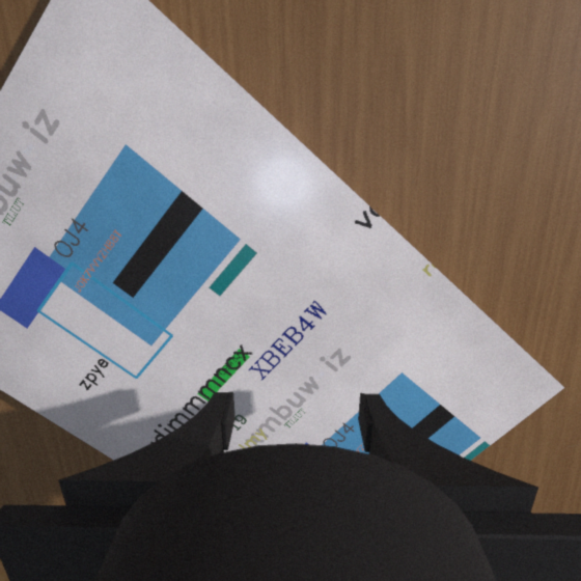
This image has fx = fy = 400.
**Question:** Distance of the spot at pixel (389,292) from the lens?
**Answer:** 15.3 centimeters

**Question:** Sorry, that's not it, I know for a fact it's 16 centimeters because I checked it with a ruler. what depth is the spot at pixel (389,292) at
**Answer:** 16 centimeters

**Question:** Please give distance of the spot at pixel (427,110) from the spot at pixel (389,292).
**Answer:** 6.9 centimeters

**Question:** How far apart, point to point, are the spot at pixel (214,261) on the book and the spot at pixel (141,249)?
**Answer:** 2.9 centimeters

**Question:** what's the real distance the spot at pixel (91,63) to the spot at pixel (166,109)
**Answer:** 2.8 centimeters

